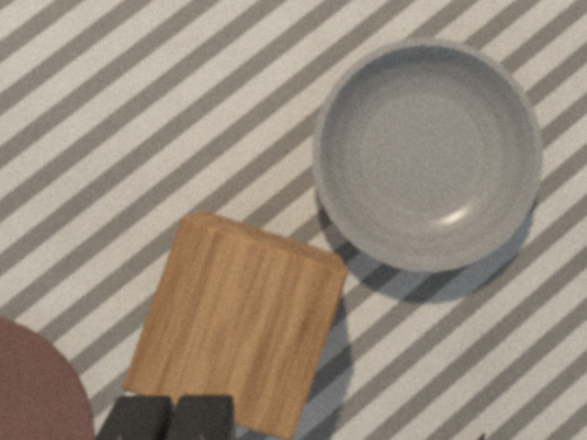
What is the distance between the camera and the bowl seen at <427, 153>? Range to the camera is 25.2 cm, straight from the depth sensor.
25.2 cm
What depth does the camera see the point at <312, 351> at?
21.1 cm
